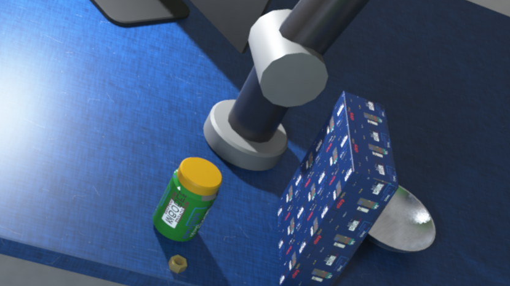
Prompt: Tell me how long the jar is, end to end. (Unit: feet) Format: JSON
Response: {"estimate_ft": 0.4}

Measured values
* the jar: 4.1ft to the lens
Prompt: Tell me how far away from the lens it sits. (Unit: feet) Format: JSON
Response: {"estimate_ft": 4.1}

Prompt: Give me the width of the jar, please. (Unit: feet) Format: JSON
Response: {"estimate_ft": 0.2}

